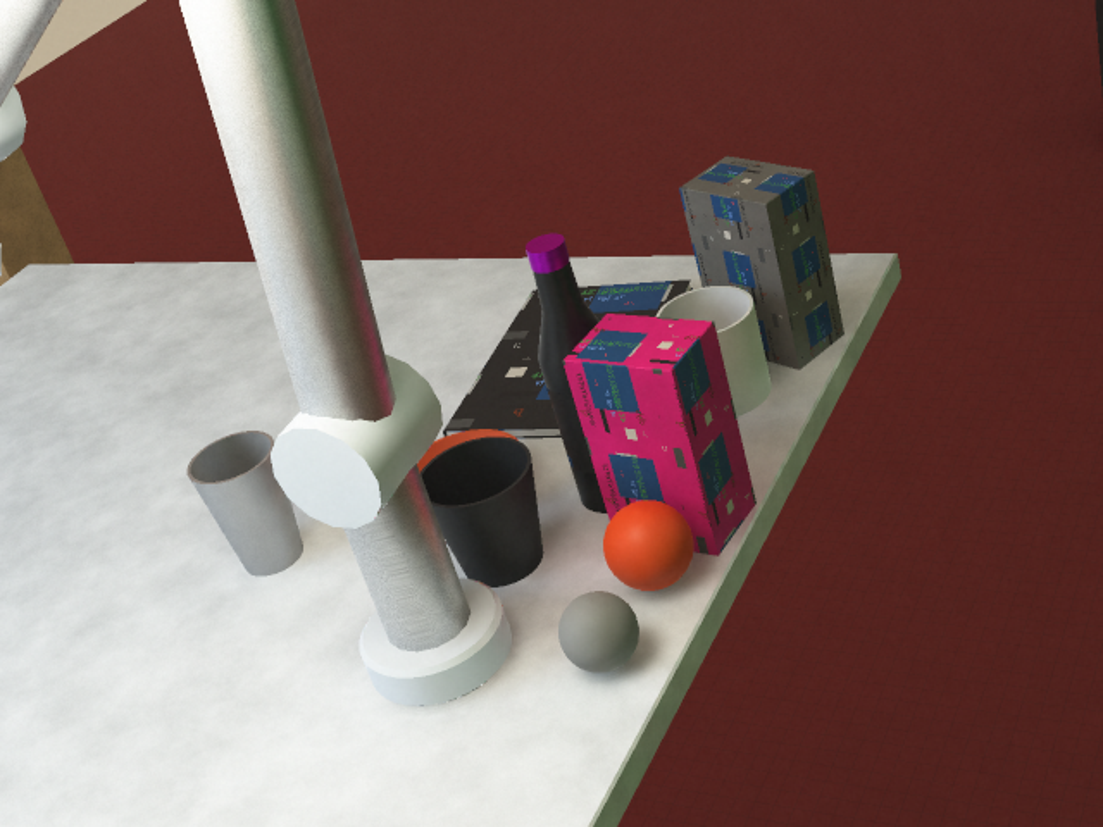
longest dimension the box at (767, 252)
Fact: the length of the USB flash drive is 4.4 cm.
18.1 cm.
